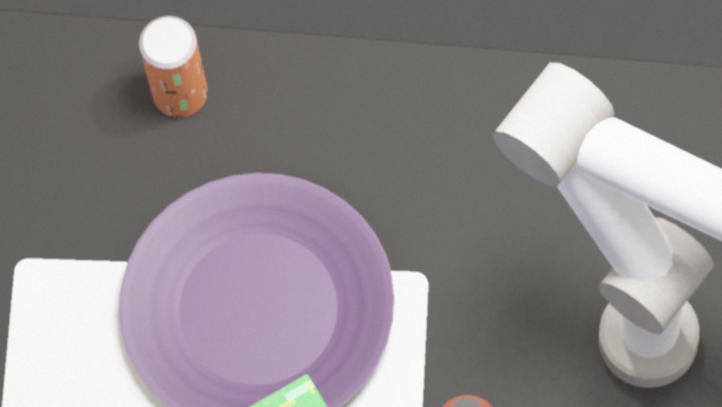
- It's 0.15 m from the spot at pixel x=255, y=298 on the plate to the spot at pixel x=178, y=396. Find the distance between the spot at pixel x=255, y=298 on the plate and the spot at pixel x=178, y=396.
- It's 0.15 m, as stated.
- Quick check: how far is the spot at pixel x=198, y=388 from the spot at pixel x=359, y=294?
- It comes to 0.22 m.
